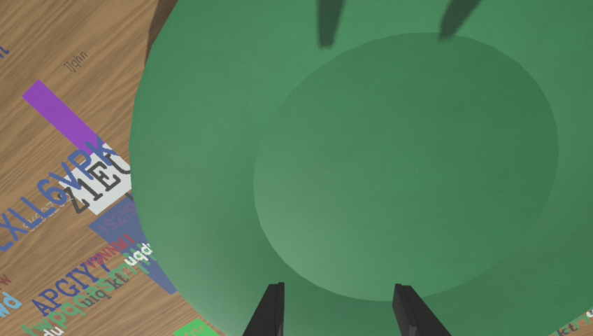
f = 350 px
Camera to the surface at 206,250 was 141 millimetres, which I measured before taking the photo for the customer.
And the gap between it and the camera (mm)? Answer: 141 millimetres
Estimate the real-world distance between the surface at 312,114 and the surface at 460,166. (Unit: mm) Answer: Around 59 millimetres
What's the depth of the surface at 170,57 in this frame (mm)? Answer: Around 106 millimetres
